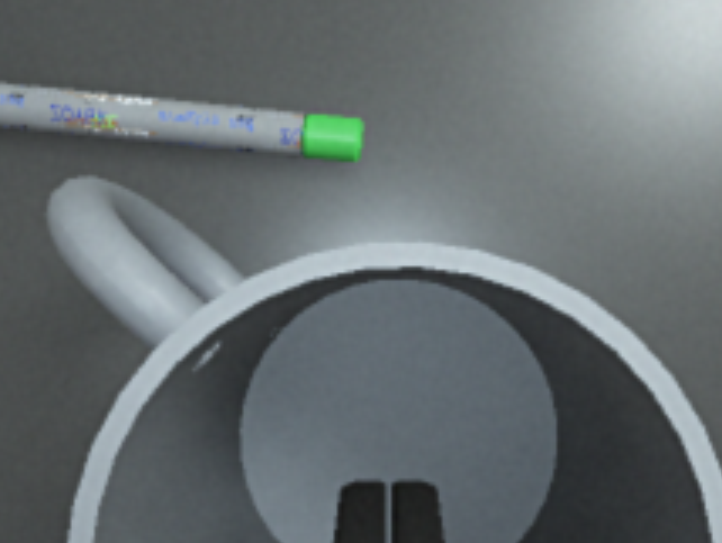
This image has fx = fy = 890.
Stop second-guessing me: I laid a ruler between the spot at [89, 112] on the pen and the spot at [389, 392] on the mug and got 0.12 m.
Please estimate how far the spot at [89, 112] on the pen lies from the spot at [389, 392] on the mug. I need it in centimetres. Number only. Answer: 12
